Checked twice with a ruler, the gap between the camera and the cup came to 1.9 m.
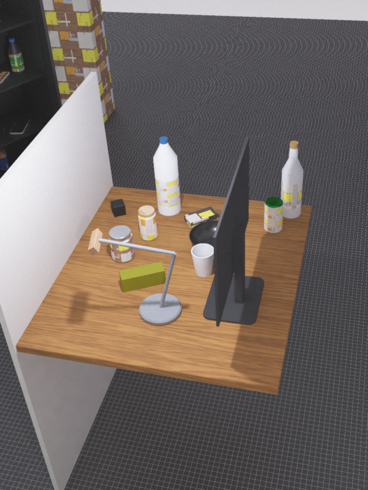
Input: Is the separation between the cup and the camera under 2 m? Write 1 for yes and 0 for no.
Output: 1
